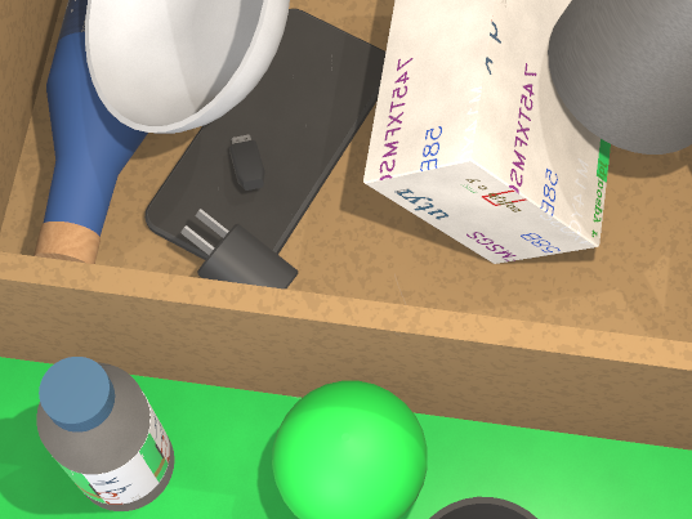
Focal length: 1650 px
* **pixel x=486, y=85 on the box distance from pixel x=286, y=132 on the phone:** 0.15 meters
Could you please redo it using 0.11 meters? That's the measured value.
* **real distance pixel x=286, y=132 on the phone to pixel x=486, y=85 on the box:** 0.11 meters
